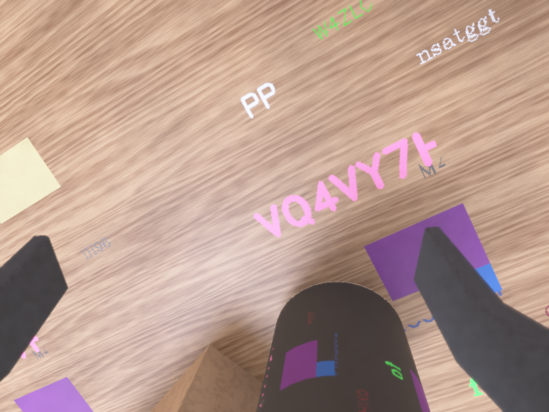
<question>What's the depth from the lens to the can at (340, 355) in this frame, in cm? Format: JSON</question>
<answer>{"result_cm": 14.7}</answer>
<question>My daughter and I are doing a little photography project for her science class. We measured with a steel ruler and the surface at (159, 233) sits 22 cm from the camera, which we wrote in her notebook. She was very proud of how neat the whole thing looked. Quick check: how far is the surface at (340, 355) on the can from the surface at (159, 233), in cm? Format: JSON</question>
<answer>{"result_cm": 12.6}</answer>
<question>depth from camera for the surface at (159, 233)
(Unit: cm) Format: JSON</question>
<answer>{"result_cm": 22}</answer>
